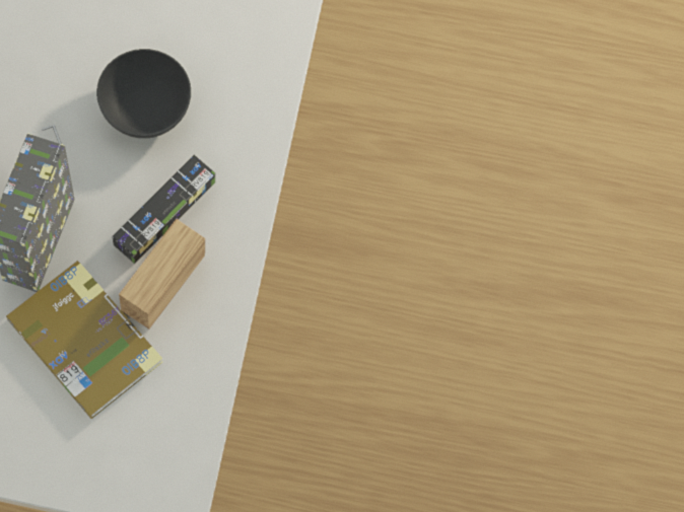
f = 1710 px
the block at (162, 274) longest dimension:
0.16 m
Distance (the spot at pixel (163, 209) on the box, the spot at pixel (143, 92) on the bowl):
0.22 m
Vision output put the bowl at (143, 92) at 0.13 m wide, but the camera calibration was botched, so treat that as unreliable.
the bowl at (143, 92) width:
0.14 m
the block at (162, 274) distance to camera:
2.52 m
